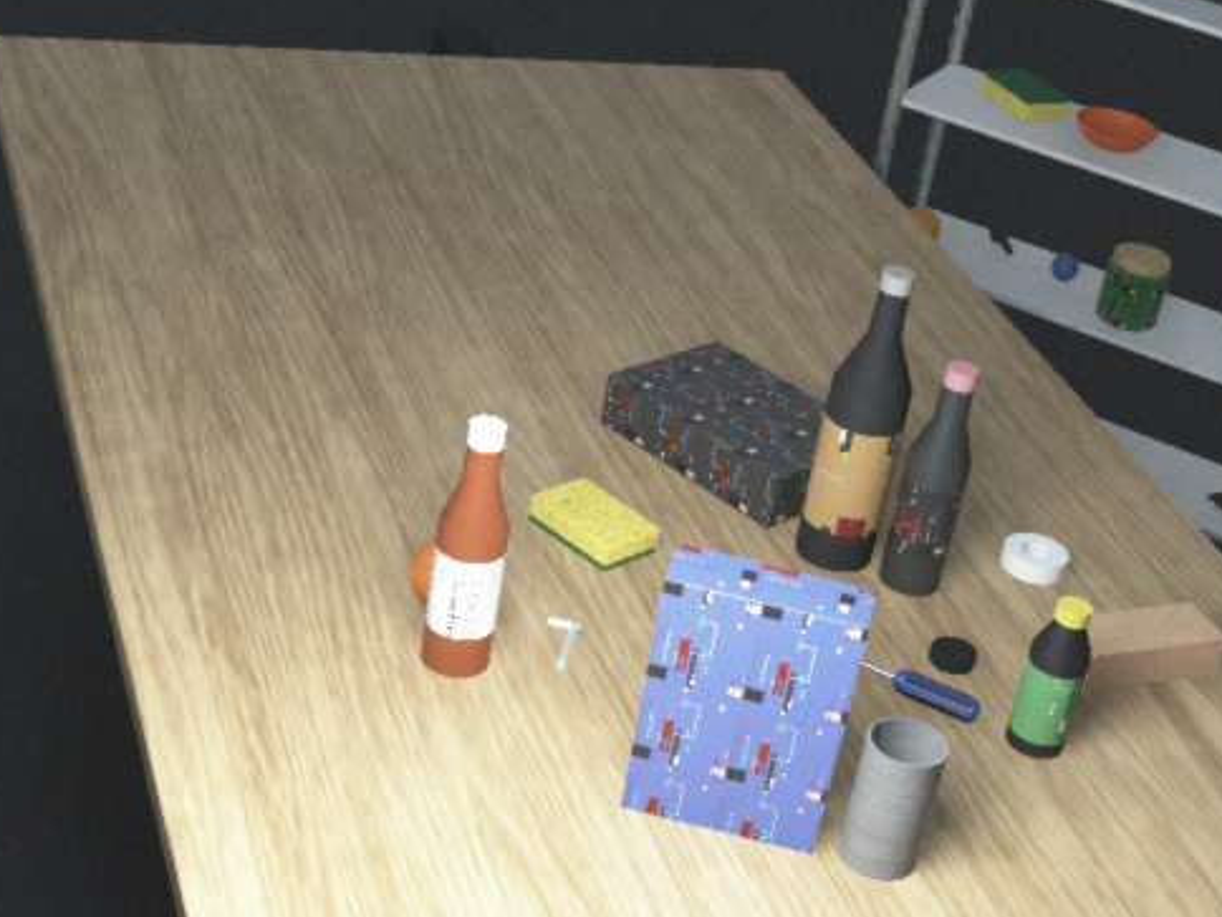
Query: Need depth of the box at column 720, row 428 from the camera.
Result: 7.7 feet
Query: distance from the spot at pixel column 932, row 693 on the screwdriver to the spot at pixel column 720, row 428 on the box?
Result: 1.3 feet
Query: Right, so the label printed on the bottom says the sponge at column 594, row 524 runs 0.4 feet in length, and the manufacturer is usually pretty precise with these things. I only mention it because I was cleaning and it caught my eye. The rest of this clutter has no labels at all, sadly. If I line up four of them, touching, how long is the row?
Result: 1.6 feet
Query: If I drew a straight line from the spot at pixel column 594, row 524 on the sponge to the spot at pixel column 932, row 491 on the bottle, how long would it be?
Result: 1.1 feet
